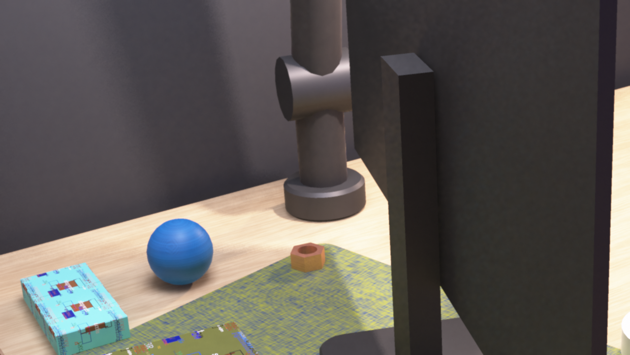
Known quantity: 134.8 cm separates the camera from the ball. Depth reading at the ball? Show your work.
Distance ≈ 134.8 cm (as stated)
So the depth is 134.8 cm.
